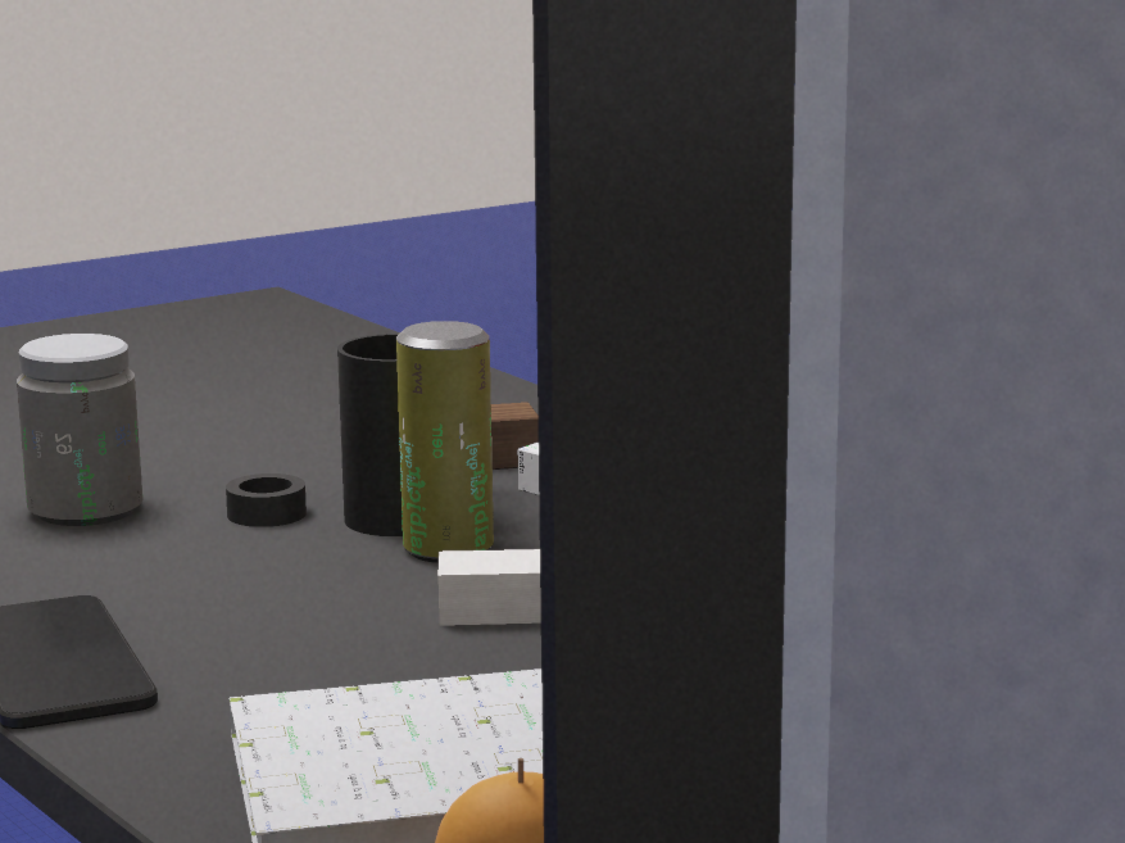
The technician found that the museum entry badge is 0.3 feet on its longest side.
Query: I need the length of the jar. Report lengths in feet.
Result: 0.4 feet.
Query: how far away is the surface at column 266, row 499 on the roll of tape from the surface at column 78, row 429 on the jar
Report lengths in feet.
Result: 0.4 feet.
